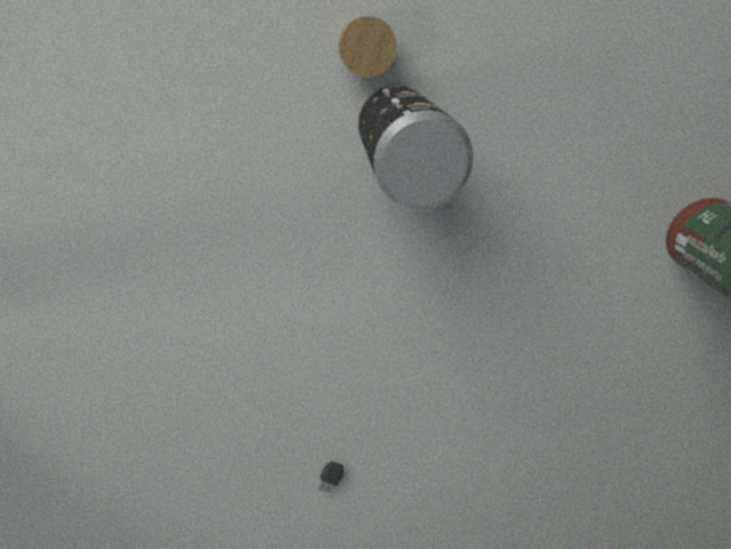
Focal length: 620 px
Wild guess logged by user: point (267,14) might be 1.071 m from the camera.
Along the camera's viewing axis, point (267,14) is 0.419 m out.
